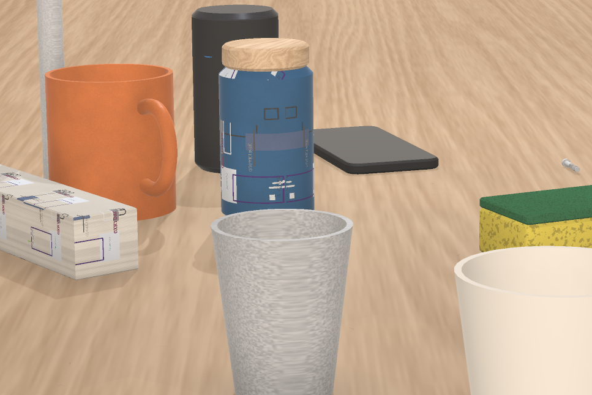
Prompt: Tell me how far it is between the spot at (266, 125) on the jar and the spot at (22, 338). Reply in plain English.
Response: It's about 290 mm.

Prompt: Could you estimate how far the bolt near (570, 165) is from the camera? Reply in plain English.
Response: Its depth is about 1440 mm.

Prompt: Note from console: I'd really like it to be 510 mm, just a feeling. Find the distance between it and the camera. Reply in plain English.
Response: Roughly 1440 mm from the viewpoint.

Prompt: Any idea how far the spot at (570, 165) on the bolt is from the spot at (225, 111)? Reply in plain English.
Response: 312 mm

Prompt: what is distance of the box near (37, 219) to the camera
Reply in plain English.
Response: That's 1166 mm.

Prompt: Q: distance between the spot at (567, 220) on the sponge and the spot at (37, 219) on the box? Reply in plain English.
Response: Approximately 323 mm.

